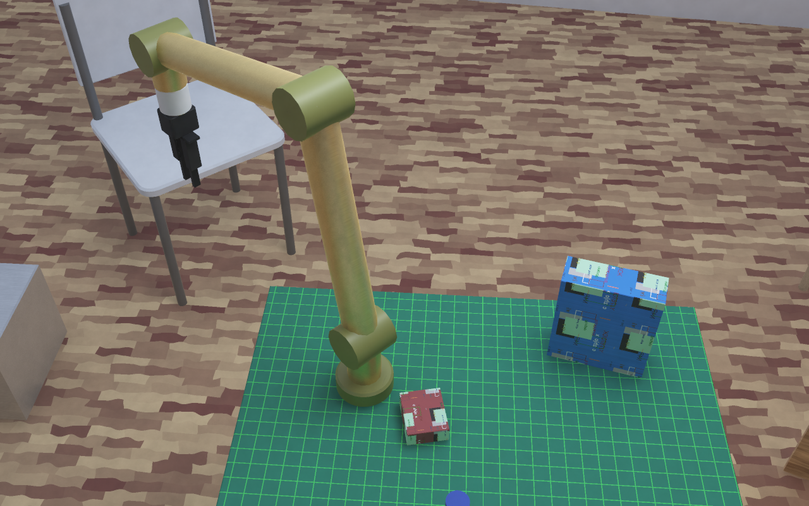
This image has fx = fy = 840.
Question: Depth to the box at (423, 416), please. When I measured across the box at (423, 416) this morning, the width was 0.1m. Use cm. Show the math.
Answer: Physical span ≈ 10.0 cm (from the question)
Edge pixels: (402, 419), (445, 413)
Apparent span = sqrt((445 - 402)^2 + (419 - 413)^2) = 43 px
Distance from the camera = focal length * physical span / apparent span = 840 * 10.0 / 43 = 195.3 cm
